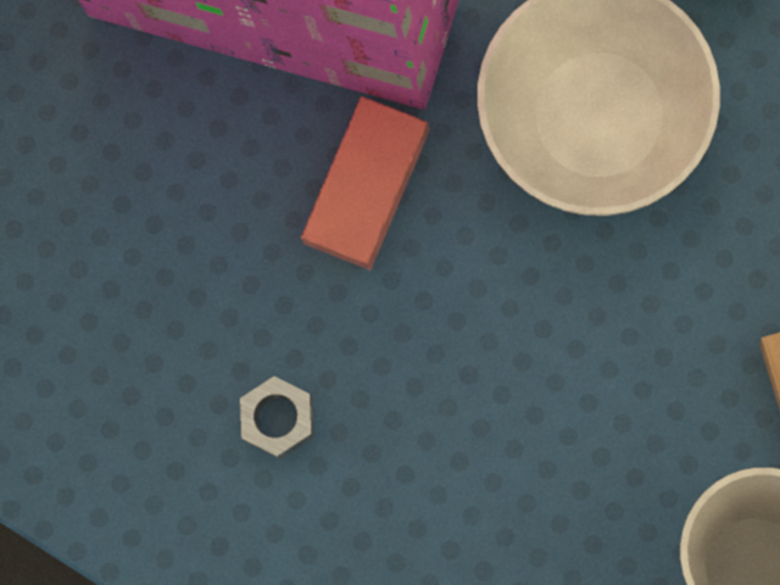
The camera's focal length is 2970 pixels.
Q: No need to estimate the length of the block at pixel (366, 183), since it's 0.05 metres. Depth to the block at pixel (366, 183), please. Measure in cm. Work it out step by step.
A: Real span = 5.0 cm (from the question)
Endpoints: (335, 255), (396, 109)
Apparent span = √((396 − 335)² + (255 − 109)²) = 158 px
Depth = focal length × real span ÷ apparent span = 2970 × 5.0 ÷ 158 = 94.0 cm
